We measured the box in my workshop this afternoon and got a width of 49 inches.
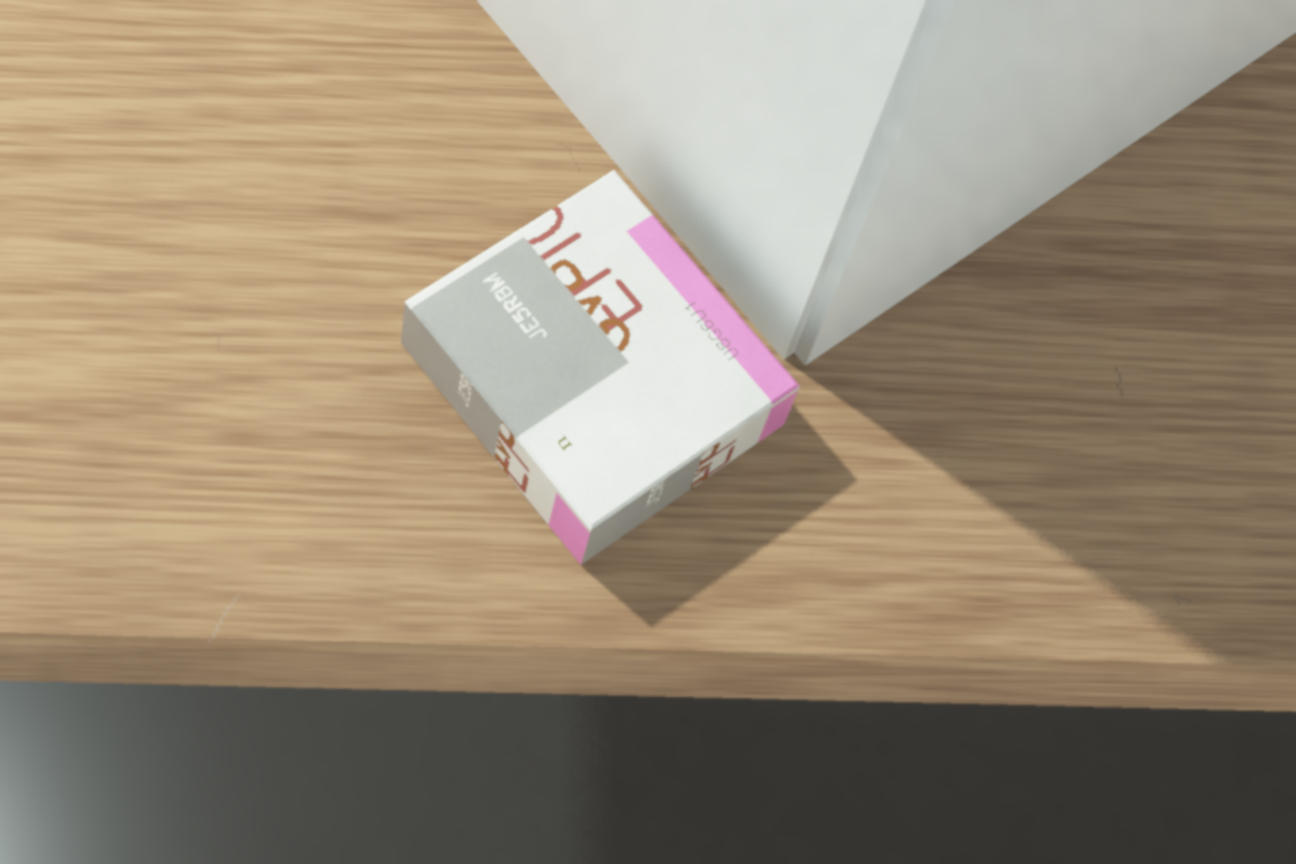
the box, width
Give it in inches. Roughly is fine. That 49 inches doesn't fit this picture. I'd estimate 3 inches.
